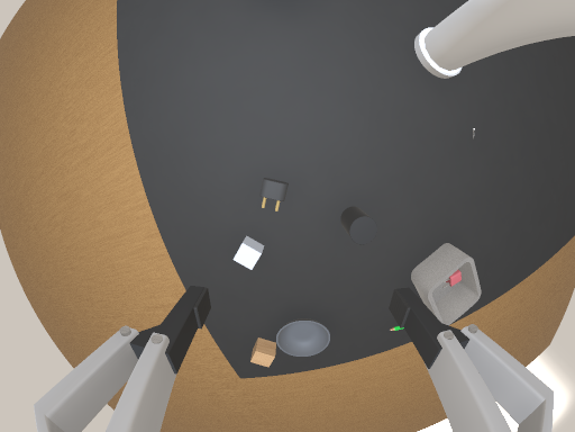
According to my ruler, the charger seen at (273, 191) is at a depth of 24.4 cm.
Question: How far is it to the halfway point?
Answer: 12.2 cm

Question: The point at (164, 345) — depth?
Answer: 5.1 cm

